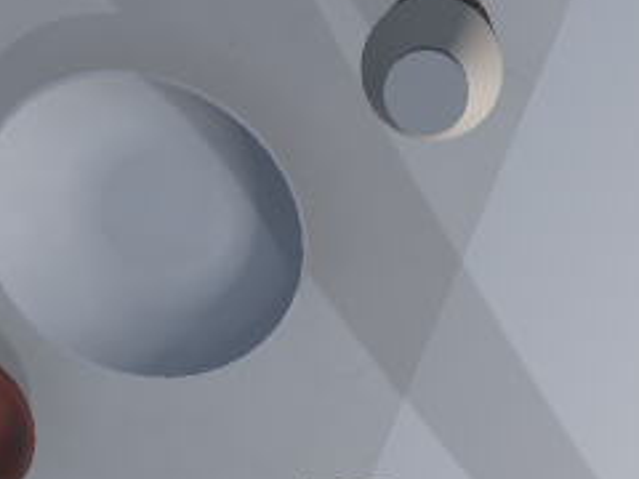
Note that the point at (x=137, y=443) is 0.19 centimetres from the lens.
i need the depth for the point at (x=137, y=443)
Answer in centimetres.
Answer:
That 0.19 centimetres doesn't fit this picture. I'd estimate 56 centimetres.
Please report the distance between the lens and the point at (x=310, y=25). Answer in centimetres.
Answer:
44 centimetres
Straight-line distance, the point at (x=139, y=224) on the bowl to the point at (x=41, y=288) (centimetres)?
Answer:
7 centimetres
